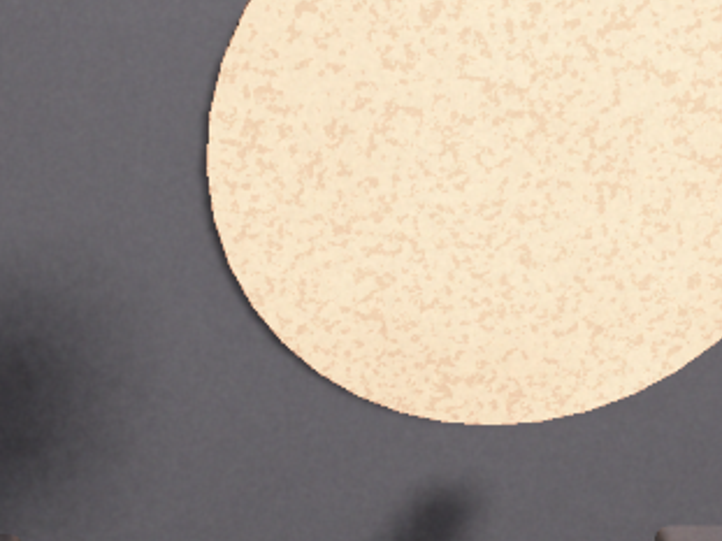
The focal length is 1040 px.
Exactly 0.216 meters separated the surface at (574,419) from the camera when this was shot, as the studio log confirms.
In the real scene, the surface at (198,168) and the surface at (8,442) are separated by 0.073 meters, point to point.
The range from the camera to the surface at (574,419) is 0.216 meters.
